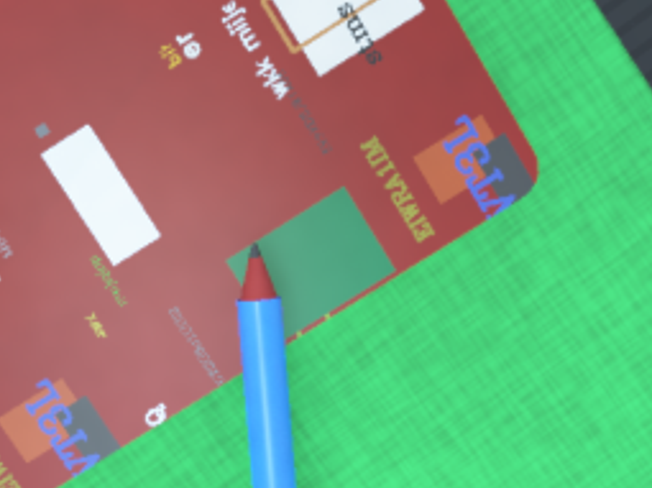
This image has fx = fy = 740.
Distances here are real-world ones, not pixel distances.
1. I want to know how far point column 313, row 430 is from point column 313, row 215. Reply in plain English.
Straight-line distance, point column 313, row 430 to point column 313, row 215: 74 mm.
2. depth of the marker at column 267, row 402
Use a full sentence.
The camera is separated from the marker at column 267, row 402 by 235 mm.
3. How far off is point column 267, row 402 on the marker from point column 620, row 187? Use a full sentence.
In the real scene, point column 267, row 402 on the marker and point column 620, row 187 are separated by 139 mm, point to point.
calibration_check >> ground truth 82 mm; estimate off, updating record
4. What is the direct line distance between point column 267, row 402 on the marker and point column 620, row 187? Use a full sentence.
The vector from point column 267, row 402 on the marker to point column 620, row 187 has a length of 82 mm.
